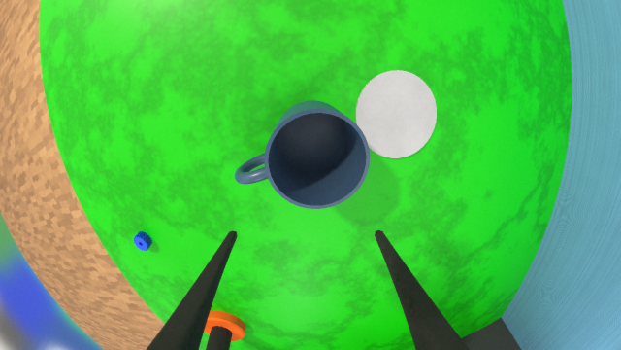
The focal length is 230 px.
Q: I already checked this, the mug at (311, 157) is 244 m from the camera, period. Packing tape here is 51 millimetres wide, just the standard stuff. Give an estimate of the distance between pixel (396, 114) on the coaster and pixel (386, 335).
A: 468 millimetres
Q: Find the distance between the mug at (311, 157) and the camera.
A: Roughly 244 millimetres. The 244 m figure must have the wrong number or unit.
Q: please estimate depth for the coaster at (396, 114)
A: 230 millimetres
